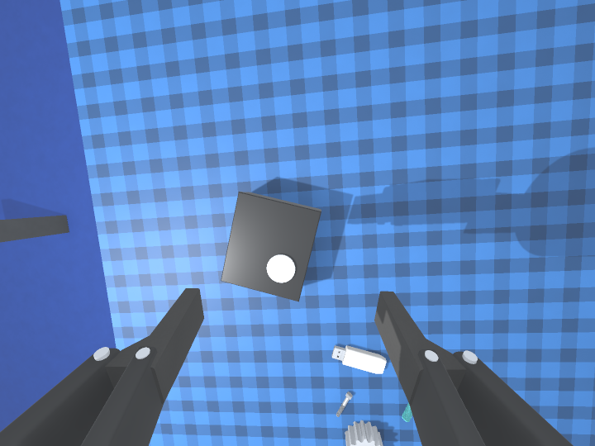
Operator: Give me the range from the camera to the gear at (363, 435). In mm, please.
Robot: 244 mm
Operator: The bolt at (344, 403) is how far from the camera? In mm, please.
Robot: 255 mm
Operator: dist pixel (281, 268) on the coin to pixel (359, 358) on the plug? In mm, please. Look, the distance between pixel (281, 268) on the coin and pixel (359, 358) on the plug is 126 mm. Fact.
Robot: 126 mm
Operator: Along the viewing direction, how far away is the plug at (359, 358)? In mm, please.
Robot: 233 mm
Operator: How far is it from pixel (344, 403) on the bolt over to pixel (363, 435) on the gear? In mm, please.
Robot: 31 mm
